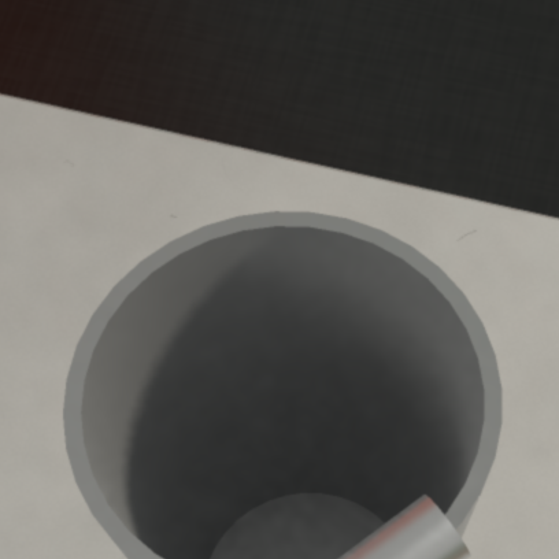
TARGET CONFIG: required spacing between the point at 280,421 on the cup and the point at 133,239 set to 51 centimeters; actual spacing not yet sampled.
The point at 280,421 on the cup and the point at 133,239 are 26 centimeters apart.
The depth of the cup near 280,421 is 37.6 centimeters.
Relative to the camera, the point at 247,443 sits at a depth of 37.9 centimeters.
